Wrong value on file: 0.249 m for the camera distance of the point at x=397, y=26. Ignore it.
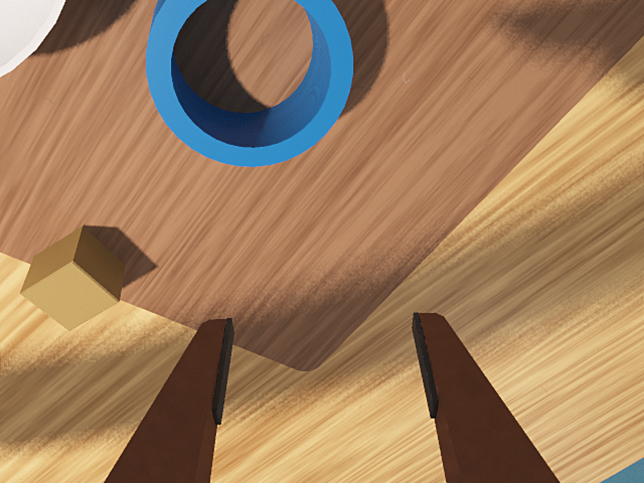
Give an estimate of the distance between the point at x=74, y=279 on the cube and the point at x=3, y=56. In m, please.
0.13 m

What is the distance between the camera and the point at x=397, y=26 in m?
0.307 m

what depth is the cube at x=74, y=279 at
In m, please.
0.313 m

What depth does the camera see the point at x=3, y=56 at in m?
0.231 m

